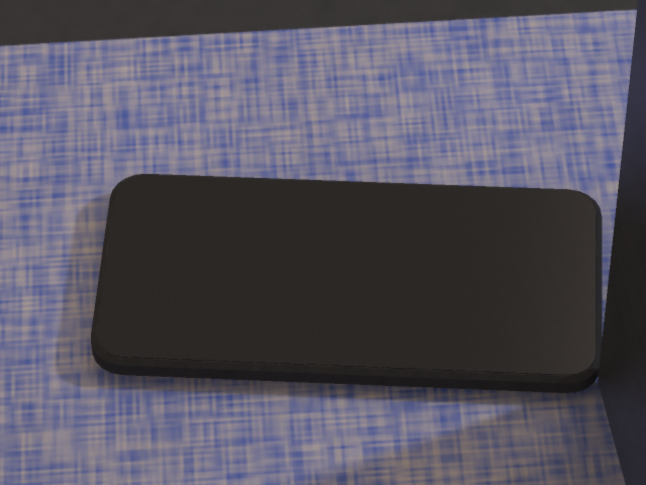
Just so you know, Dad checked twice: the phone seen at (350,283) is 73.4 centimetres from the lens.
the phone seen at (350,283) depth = 73.4 centimetres
